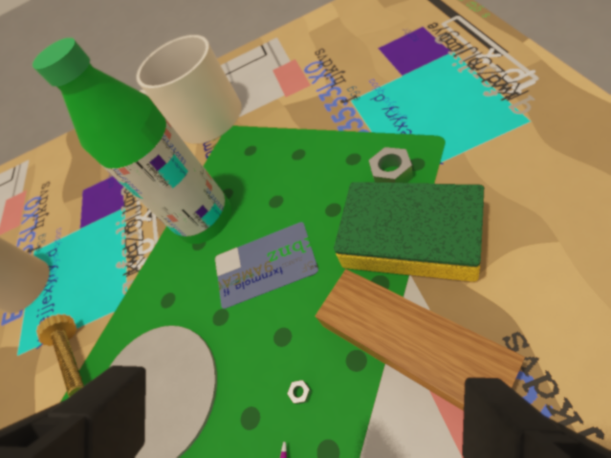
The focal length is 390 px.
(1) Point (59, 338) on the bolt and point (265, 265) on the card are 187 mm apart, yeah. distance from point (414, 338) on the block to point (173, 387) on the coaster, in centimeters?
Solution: Straight line: 18.2 cm.
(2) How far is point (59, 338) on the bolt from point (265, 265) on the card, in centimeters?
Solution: 18.7 cm
